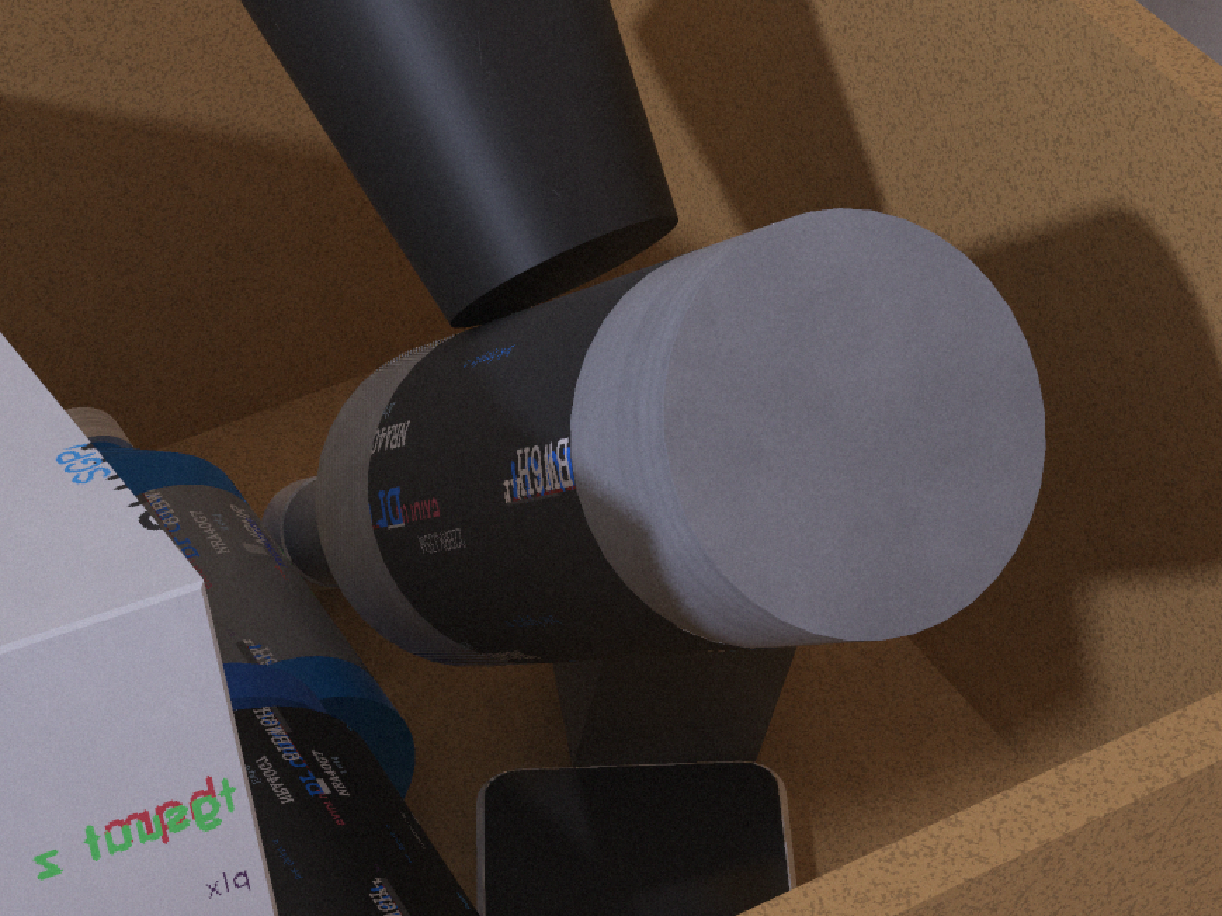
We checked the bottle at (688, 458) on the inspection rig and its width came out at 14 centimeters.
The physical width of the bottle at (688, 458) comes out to 14 centimeters.
